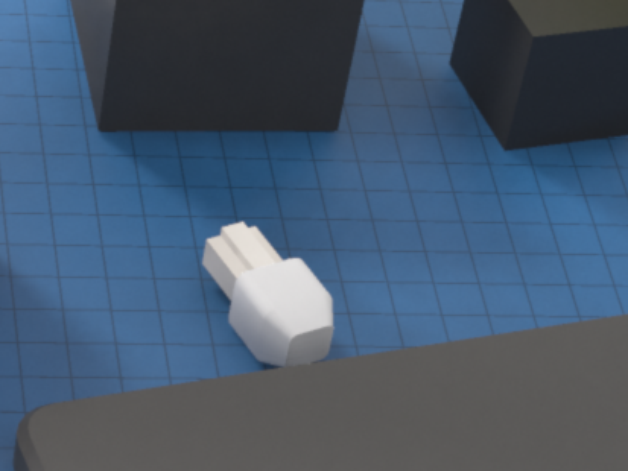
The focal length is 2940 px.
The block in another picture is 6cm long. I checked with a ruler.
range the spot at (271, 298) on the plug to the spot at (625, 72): 11cm
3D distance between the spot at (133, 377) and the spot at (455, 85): 13cm
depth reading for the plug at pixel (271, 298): 58cm
